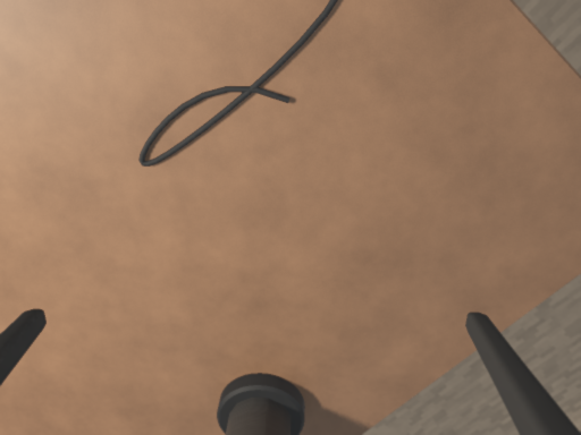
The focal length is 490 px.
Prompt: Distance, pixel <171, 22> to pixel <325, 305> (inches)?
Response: About 10.8 inches.

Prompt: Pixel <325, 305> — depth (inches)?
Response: About 18.1 inches.

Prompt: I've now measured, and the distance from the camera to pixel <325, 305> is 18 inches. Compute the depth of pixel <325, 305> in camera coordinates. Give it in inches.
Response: 18 inches.

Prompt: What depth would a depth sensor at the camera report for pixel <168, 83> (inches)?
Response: About 14.8 inches.

